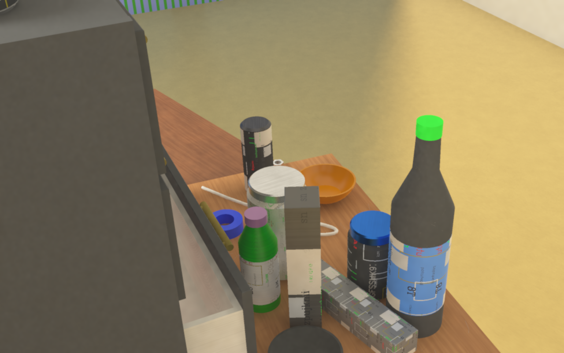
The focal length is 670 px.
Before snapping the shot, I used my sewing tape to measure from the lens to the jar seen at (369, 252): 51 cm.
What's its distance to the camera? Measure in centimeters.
51 cm
